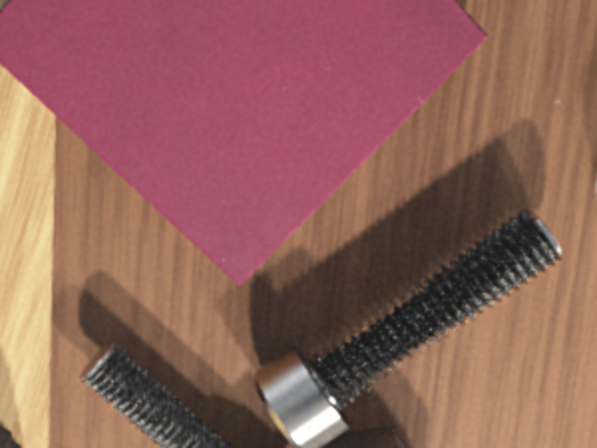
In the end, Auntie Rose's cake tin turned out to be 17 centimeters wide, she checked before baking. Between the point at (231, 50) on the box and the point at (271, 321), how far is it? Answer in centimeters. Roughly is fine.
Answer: I get 9 centimeters.
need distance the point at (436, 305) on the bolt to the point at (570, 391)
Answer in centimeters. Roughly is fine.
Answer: approx 7 centimeters
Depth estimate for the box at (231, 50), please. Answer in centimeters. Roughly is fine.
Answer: Close to 24 centimeters.
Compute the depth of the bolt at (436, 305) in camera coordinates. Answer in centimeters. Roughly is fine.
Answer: It's 27 centimeters away.
